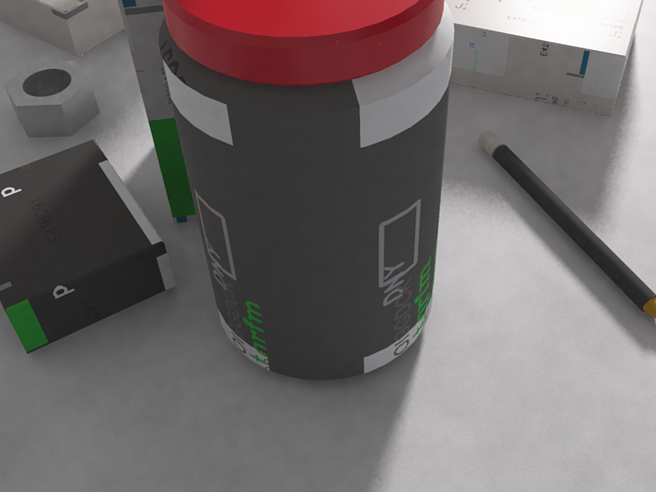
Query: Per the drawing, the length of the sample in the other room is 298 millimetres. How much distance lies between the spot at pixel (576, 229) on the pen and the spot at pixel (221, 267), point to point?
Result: ~162 millimetres
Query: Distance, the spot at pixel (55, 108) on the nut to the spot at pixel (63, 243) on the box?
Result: ~109 millimetres
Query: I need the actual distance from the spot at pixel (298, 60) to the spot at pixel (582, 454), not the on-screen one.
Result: ~175 millimetres
